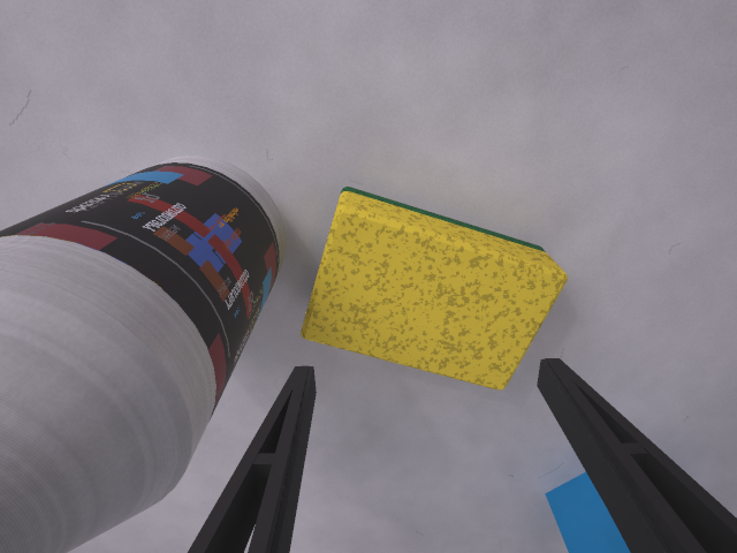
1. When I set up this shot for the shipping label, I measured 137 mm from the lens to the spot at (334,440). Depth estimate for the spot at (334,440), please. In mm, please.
137 mm
